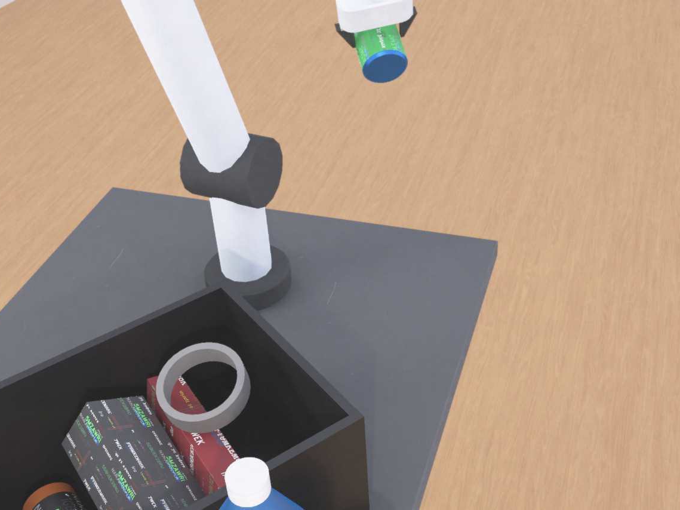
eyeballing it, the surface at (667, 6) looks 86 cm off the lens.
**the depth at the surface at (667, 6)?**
409.2 cm

